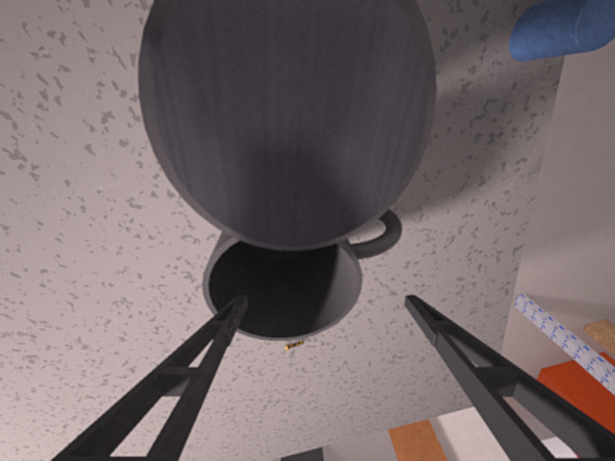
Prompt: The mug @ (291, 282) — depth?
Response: About 18.6 cm.

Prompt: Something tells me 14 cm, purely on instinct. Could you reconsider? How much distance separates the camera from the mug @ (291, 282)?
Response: Depth: 18.6 cm.

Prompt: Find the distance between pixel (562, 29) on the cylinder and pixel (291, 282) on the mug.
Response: The distance is about 22.1 cm.

